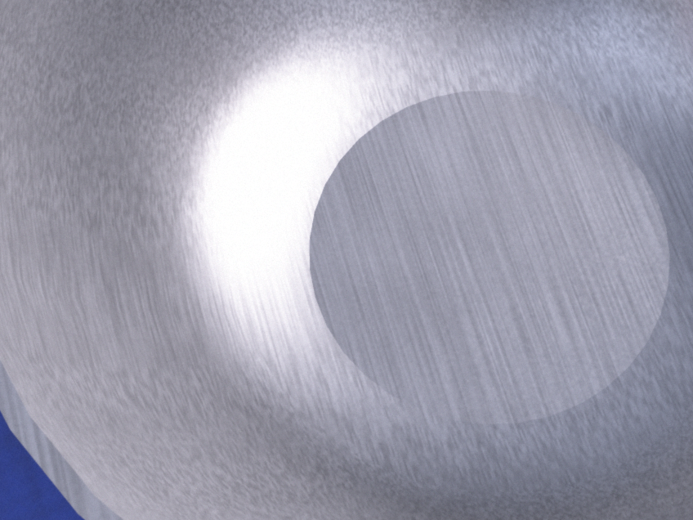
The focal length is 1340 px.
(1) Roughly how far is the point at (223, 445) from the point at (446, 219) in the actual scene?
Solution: 63 millimeters.
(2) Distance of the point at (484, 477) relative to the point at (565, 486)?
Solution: 14 millimeters.
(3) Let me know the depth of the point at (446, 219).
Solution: 253 millimeters.
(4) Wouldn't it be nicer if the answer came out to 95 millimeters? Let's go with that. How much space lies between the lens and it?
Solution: 253 millimeters.
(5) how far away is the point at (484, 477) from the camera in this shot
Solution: 232 millimeters.
